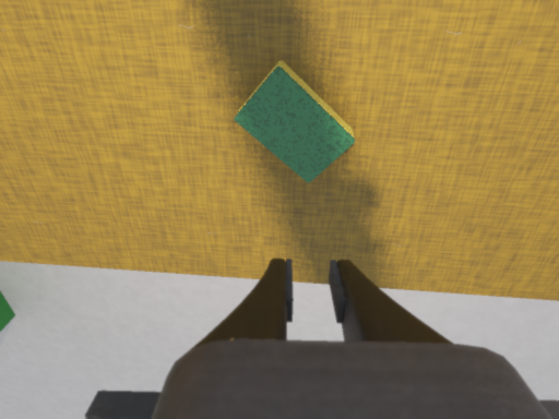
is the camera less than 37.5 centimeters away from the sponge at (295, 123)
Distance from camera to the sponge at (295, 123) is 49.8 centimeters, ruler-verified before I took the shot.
No.

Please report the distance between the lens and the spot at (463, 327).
248.3 centimeters.

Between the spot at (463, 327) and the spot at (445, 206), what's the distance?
231.4 centimeters.

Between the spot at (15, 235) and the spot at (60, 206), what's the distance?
15.5 centimeters.

